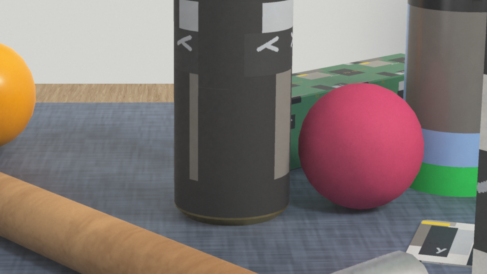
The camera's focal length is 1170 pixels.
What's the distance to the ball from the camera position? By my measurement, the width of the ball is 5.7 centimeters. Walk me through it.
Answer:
True size = 5.7 cm (given)
Edges: (298, 146), (423, 146)
Size in the image = 423 - 298 = 125 px
Depth = focal length · true size / size in the image = 1170 · 5.7 / 125 = 53.4 cm
